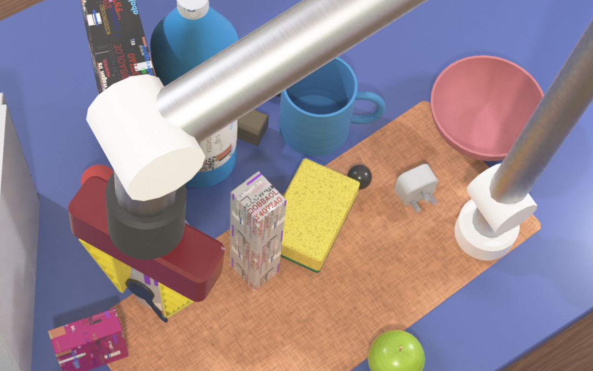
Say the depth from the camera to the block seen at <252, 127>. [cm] 130.9 cm
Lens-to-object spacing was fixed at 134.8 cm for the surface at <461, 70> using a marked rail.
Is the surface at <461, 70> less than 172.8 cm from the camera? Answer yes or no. Yes
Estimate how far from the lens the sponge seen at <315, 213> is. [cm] 125.4 cm
